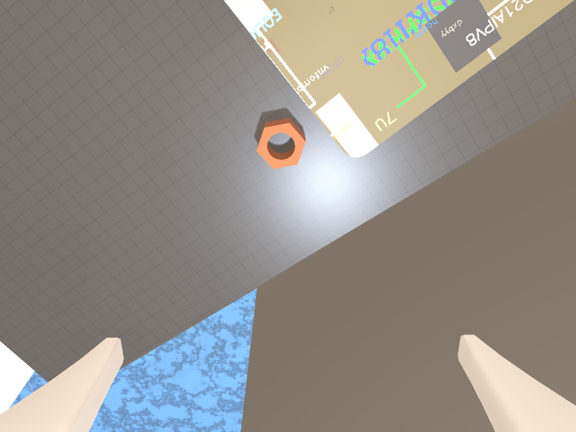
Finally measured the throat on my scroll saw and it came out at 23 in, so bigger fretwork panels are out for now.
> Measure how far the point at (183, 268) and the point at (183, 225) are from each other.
about 1.3 in
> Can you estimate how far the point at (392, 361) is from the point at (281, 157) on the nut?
about 13 in
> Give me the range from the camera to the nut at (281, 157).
about 11.4 in
